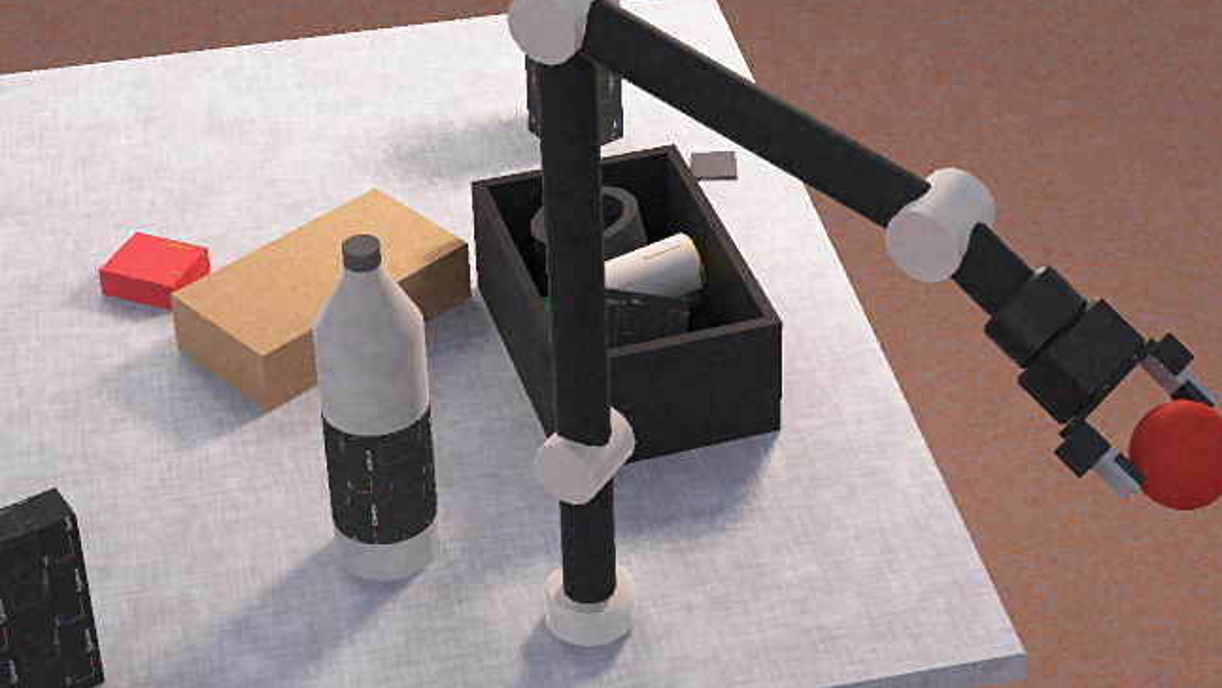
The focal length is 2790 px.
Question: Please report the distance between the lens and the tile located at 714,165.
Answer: Seen from the camera, the tile located at 714,165 lies at a depth of 2.83 m.

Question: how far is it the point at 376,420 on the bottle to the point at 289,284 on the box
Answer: Going straight from the point at 376,420 on the bottle to the point at 289,284 on the box covers 0.37 m.

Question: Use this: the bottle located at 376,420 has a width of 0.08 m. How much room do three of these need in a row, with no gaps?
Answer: It works out to 0.24 m.

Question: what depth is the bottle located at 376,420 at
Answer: The bottle located at 376,420 sits 2.04 m from the camera.

